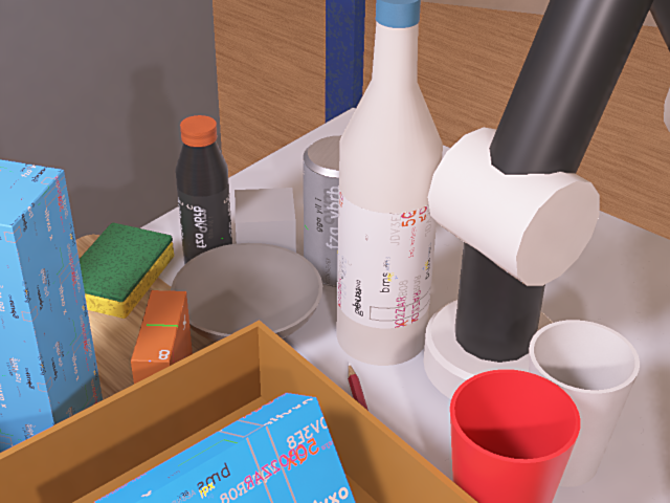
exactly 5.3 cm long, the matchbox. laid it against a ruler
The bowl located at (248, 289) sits 91 cm from the camera.
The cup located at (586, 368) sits 74.3 cm from the camera.
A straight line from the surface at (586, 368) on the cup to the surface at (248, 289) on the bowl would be 31.1 cm long.
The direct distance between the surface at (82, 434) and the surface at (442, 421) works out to 27 cm.
